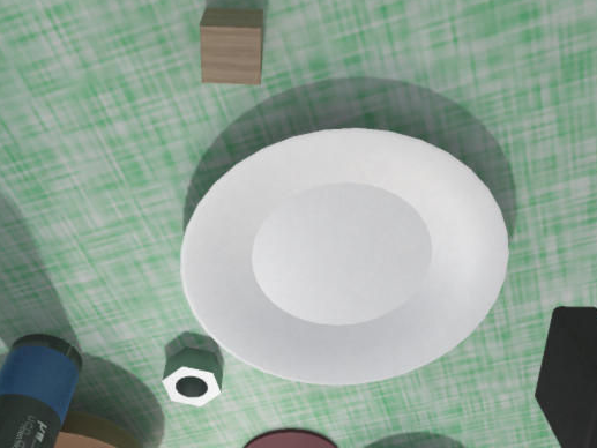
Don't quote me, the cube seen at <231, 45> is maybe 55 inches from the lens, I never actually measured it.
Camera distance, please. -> Around 12.3 inches
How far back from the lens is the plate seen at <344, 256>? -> Around 16.6 inches
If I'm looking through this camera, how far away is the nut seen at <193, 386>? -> Around 19.1 inches
